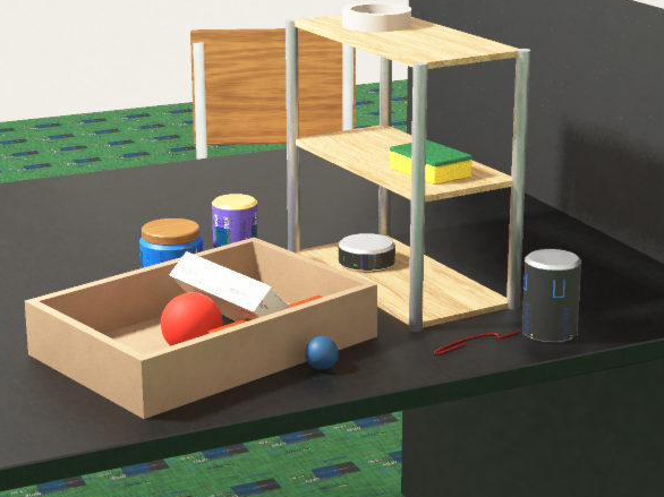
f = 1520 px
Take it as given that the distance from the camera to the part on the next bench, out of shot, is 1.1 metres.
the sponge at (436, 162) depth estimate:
2.05 metres
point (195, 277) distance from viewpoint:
2.02 metres
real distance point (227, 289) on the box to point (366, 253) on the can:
0.33 metres
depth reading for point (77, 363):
1.89 metres
